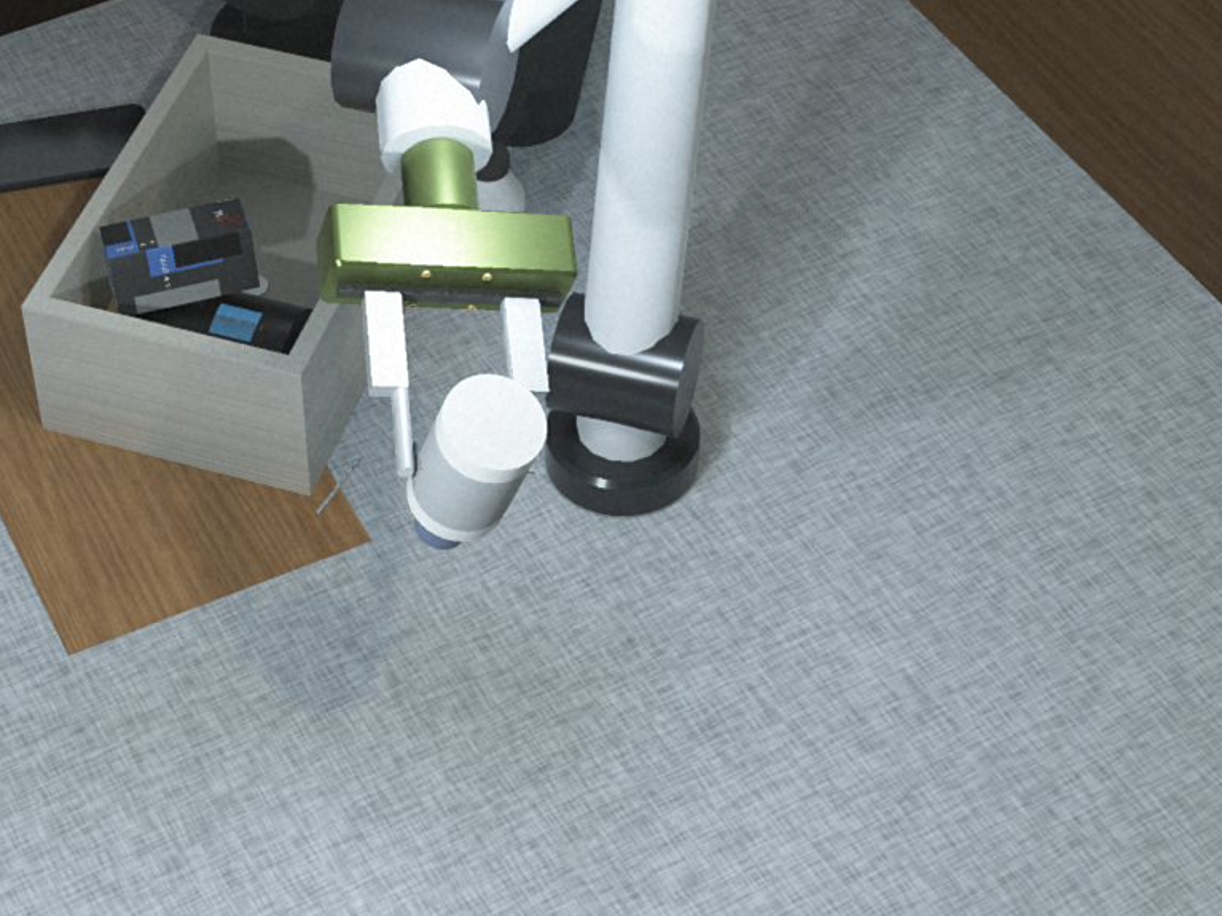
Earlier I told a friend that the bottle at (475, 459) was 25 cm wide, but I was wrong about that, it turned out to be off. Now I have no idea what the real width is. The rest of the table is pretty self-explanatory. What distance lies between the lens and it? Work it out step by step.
Real span: about 5.3 cm
Edge pixels: (425, 440), (518, 486)
Apparent span = sqrt((518 - 425)^2 + (486 - 440)^2) = 104 px
Focal length: about 2830 px
Distance = focal length * real span / apparent span = 2830 * 5.3 / 104 = 144.2 cm
